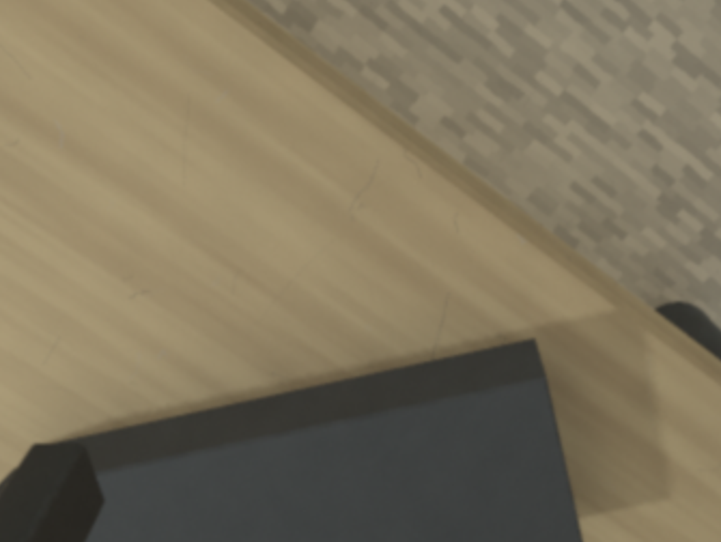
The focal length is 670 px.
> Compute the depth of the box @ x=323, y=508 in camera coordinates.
174 mm
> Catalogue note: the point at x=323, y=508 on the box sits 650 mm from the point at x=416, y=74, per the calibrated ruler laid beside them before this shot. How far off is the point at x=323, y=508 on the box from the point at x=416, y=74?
650 mm
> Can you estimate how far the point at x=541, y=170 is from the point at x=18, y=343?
665 mm
